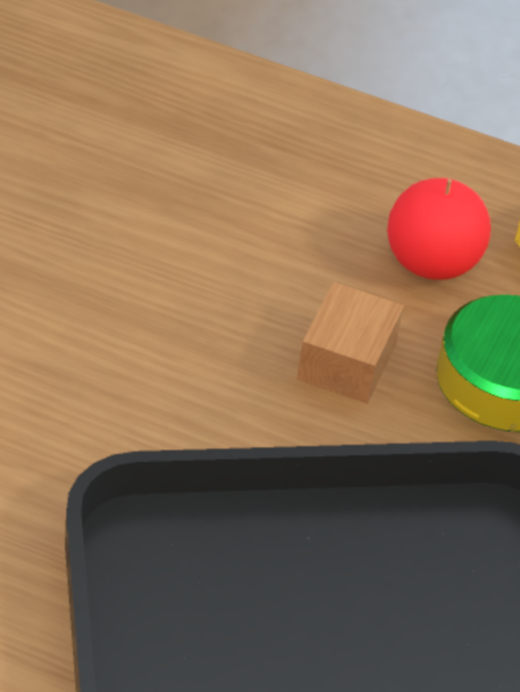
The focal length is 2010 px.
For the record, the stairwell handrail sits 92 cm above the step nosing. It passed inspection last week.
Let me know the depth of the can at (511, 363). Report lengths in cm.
115.4 cm.
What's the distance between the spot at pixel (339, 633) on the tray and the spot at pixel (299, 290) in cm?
25.8 cm.
